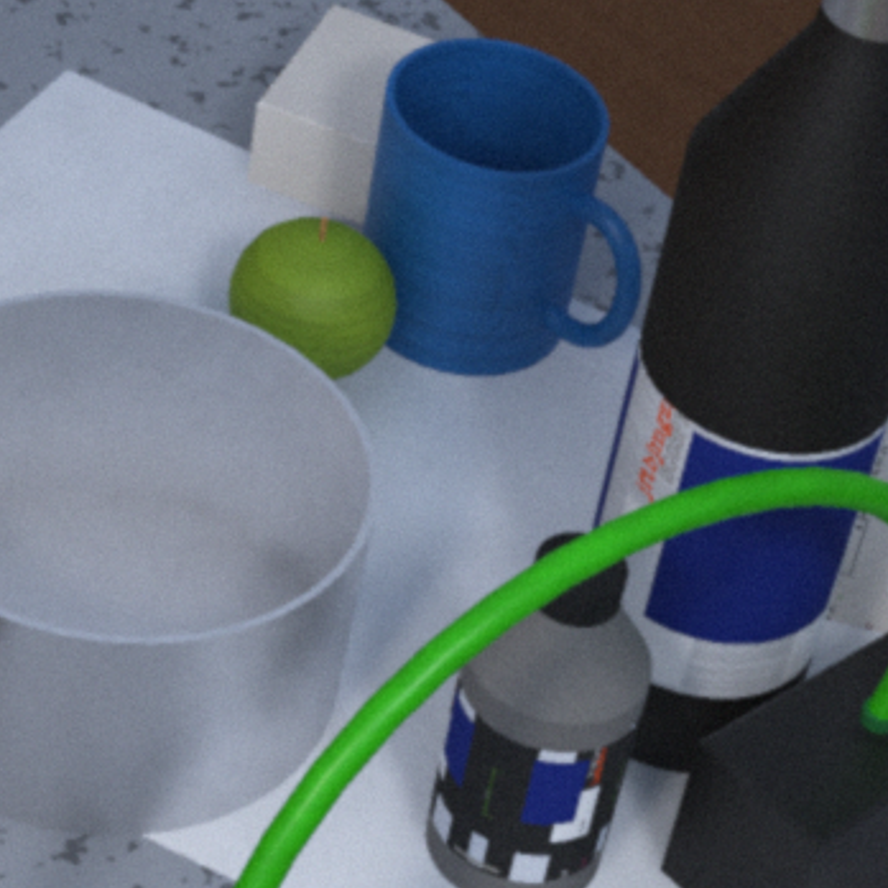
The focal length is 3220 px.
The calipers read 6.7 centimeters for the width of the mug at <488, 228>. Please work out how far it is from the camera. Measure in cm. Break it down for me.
True span ≈ 6.7 cm, as given
Opposite edges: (362, 230), (595, 182)
Span in the image = sqrt((595 - 362)^2 + (230 - 182)^2) = 238 px
Depth = focal length * true span / span in the image = 3220 * 6.7 / 238 = 90.6 cm
